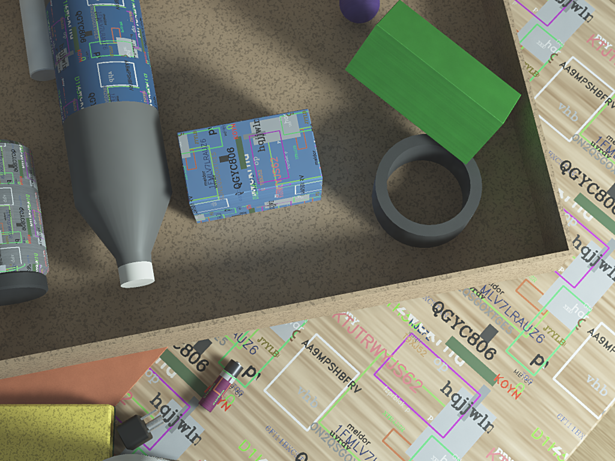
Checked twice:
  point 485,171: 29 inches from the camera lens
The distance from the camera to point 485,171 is 29 inches.
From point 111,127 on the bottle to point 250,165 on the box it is 4 inches.
